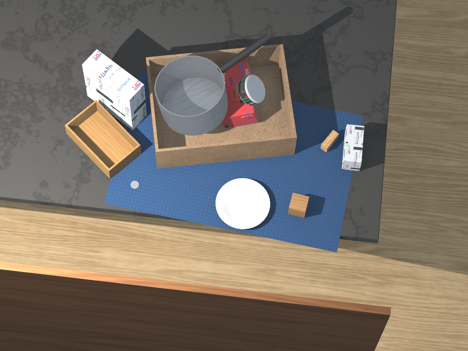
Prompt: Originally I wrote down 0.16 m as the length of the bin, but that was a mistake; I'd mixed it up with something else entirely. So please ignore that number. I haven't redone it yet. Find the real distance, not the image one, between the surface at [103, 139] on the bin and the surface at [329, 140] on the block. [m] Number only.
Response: 0.66

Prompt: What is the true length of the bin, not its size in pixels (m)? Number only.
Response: 0.21

